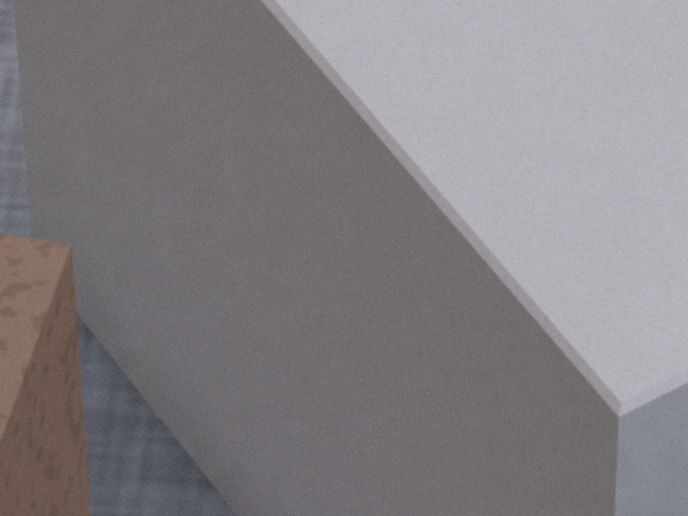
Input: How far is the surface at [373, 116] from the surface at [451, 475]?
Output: 43mm or so.
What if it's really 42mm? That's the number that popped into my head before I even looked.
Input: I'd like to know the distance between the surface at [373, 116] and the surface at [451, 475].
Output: I get 43mm.
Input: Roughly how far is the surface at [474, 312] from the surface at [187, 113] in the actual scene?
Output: That's roughly 61mm.
